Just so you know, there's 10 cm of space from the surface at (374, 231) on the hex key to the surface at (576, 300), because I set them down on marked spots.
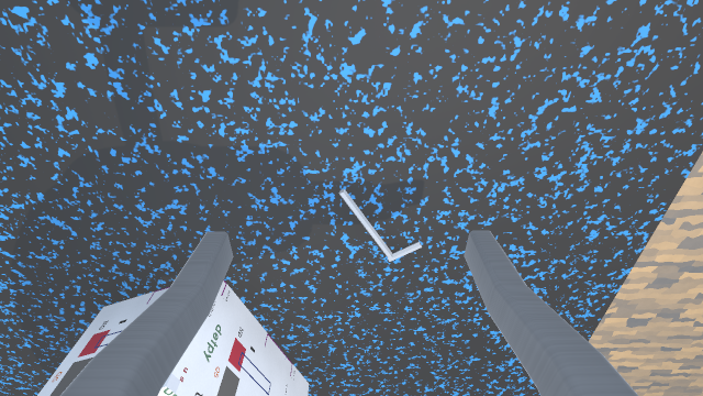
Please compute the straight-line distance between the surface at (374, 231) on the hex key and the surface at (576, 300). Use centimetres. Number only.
10
